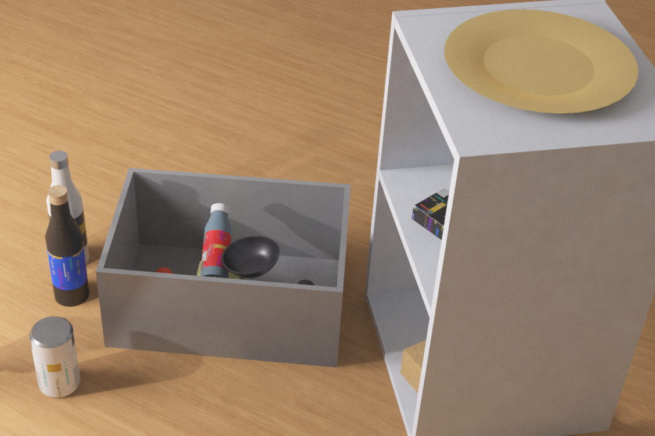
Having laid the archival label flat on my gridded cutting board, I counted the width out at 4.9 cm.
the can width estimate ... 6 cm
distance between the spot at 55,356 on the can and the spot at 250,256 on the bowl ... 35 cm
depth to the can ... 168 cm
